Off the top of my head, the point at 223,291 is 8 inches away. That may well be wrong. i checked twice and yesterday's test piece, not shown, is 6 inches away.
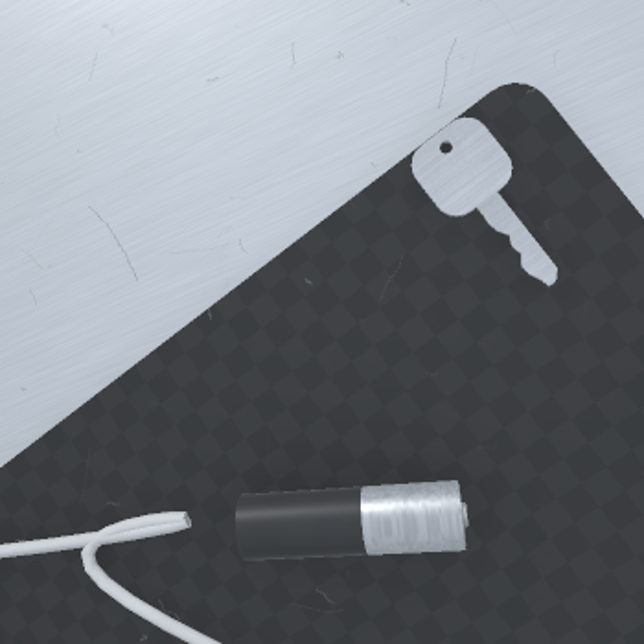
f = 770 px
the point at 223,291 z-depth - 10 inches
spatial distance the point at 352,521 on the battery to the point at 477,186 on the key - 4 inches
